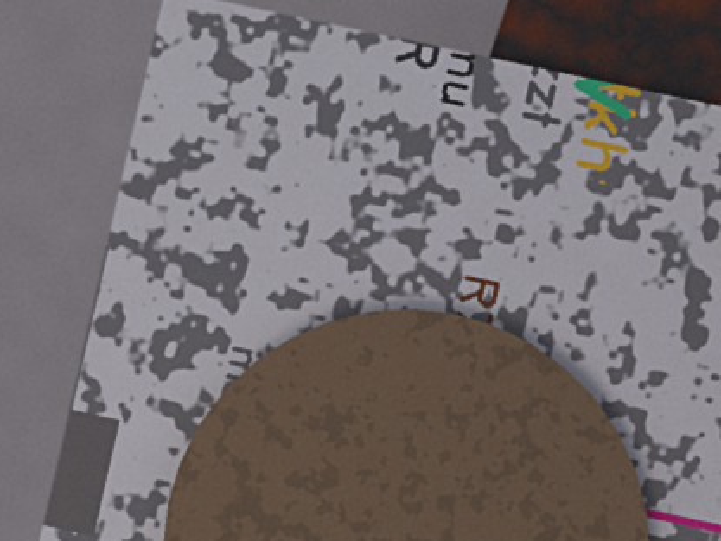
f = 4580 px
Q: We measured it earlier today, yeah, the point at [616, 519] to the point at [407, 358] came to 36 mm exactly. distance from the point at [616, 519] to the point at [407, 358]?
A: 36 mm
